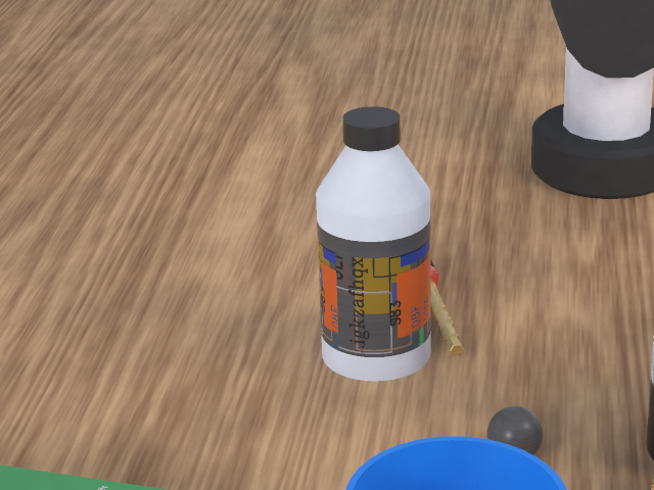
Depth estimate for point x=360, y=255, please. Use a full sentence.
The scene depth at point x=360, y=255 is 83 centimetres.
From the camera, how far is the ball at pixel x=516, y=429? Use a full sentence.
The z-distance from the camera to the ball at pixel x=516, y=429 is 77.4 centimetres.
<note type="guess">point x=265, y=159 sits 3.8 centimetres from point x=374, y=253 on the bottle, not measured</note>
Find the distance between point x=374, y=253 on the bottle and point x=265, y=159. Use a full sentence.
A string stretched from point x=374, y=253 on the bottle to point x=265, y=159 would measure 32.5 centimetres.
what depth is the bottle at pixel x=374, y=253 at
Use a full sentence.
Relative to the camera, the bottle at pixel x=374, y=253 sits at a depth of 82.8 centimetres.
